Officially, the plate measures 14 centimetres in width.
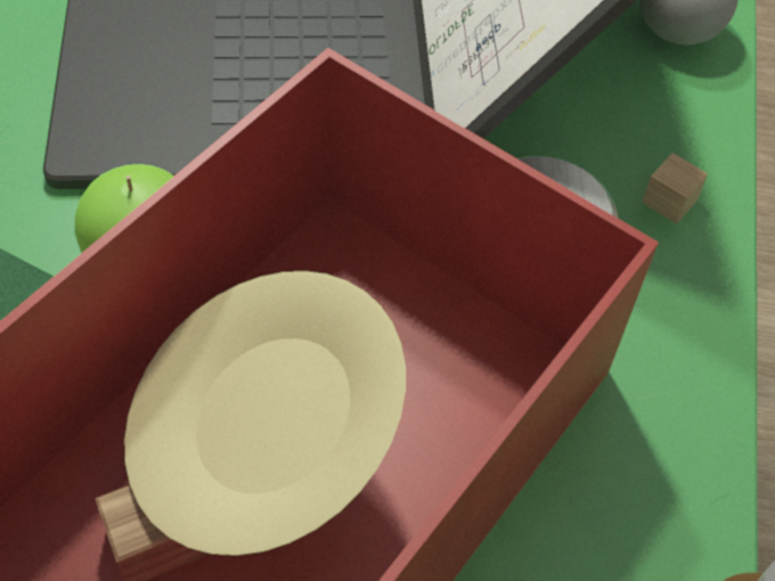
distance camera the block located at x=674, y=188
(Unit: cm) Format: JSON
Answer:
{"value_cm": 68.9}
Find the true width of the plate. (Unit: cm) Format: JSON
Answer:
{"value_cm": 14}
